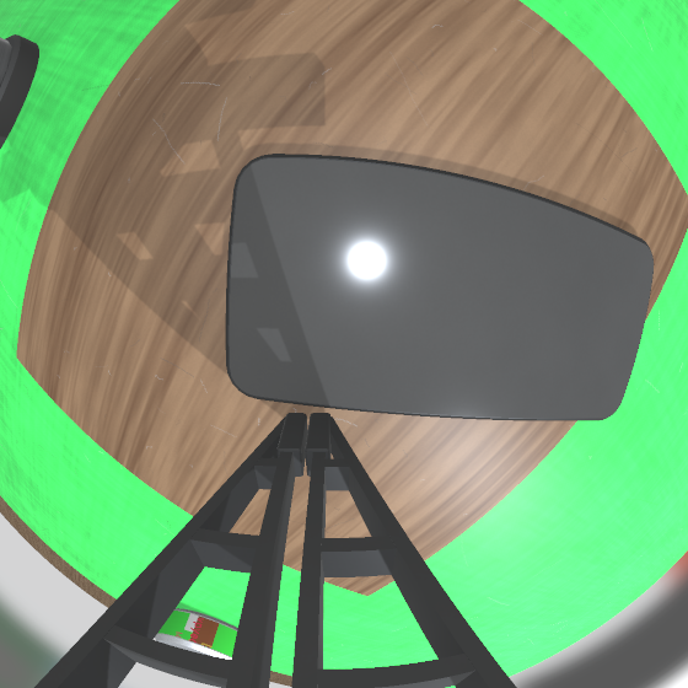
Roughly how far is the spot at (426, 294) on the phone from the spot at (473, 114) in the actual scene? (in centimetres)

6.5

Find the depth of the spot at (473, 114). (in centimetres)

7.8

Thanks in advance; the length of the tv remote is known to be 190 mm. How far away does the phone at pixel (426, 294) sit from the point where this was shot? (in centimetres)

8.8

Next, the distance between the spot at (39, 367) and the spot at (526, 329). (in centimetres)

22

